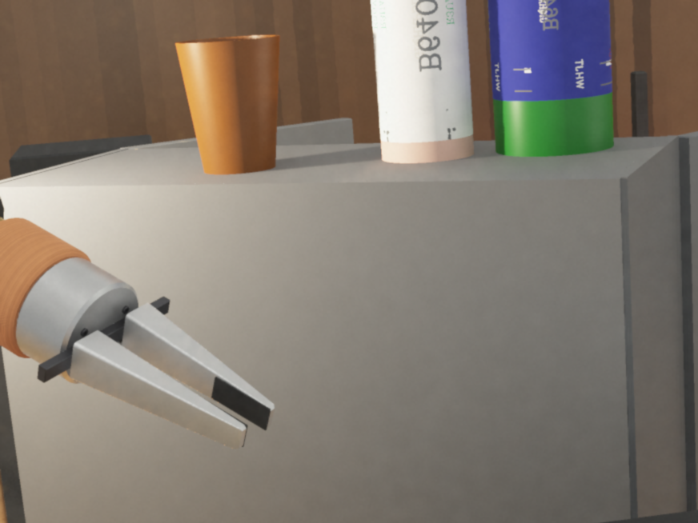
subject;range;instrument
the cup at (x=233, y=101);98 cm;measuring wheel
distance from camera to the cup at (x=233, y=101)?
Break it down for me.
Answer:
Depth = 98.0 cm (as stated)
Answer: 98.0 cm
